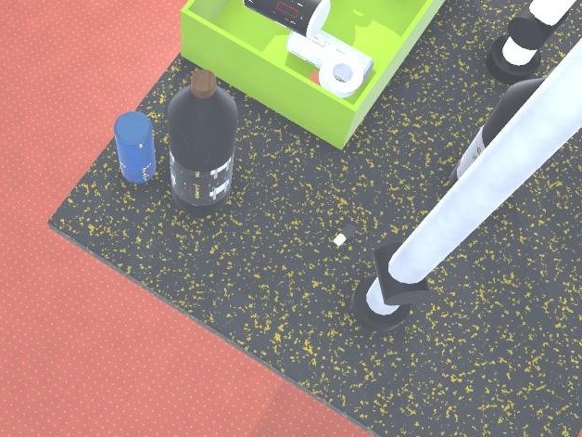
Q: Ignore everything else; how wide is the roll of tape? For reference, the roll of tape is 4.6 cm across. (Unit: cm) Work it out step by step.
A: Actual span ≈ 4.6 cm (as stated)
There's nothing to calculate: the width is 4.6 cm.
